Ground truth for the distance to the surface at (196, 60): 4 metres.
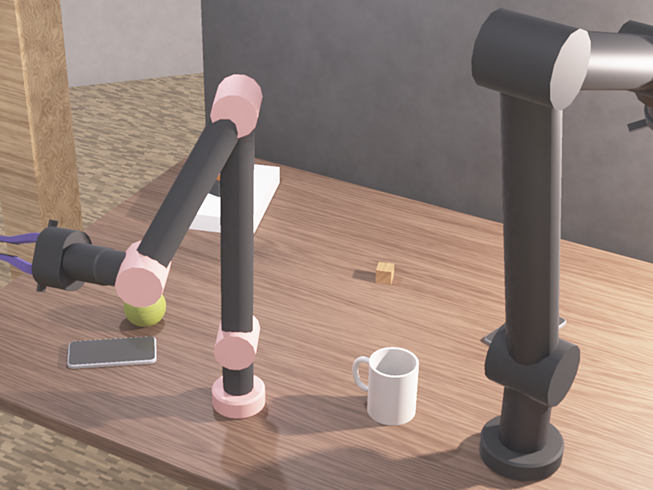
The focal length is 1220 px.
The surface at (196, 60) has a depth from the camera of 4 metres.
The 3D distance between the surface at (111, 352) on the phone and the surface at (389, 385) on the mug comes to 0.4 metres.
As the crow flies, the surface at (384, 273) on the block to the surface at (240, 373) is 0.3 metres.
